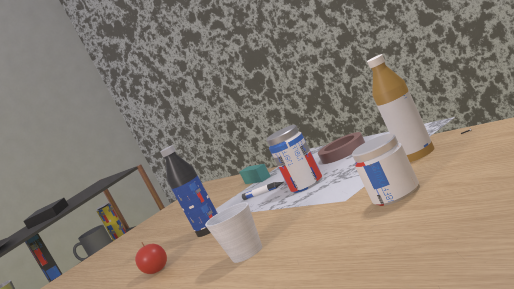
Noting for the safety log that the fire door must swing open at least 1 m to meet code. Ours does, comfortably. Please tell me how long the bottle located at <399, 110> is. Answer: 0.2 m
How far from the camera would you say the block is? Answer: 1.85 m
